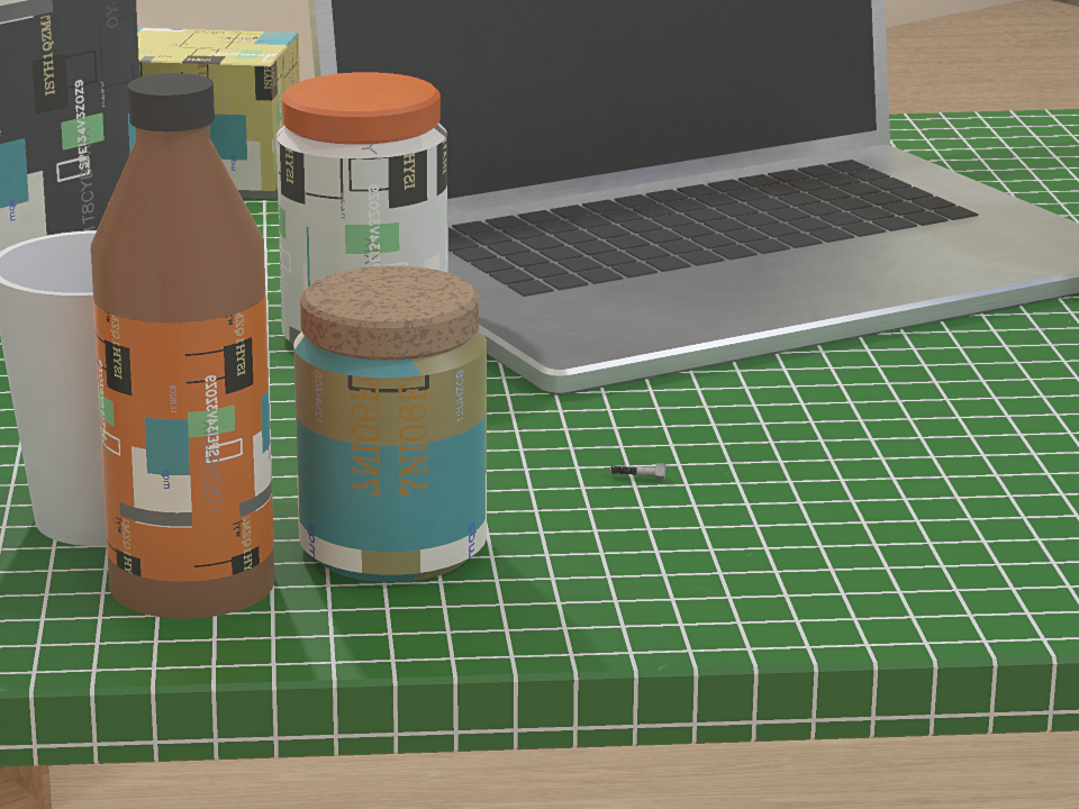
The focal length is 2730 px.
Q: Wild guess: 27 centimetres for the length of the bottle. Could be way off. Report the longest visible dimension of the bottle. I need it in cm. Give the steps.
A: Depth: about 97.6 cm
Opposite edges: (168, 73), (196, 617)
Size in the image = sqrt((196 - 168)^2 + (617 - 73)^2) = 545 px
Physical size = depth * size in the image / focal length = 97.6 * 545 / 2730 = 19.5 cm
